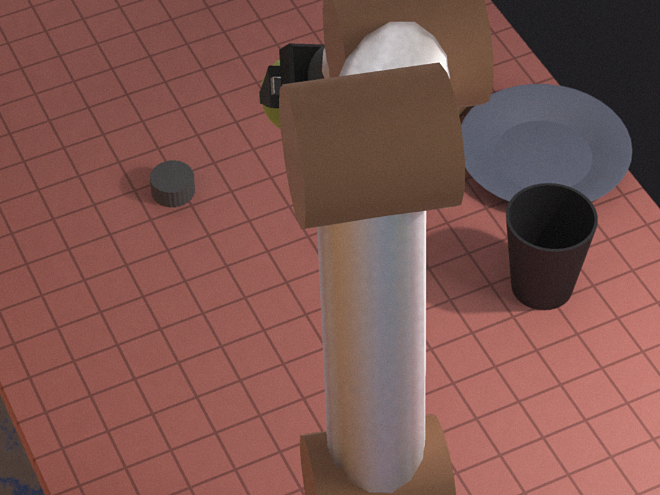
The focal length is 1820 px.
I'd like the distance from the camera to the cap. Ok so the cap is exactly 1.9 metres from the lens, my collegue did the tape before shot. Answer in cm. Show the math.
Distance = 190.0 cm, as given
Answer: 190.0 cm
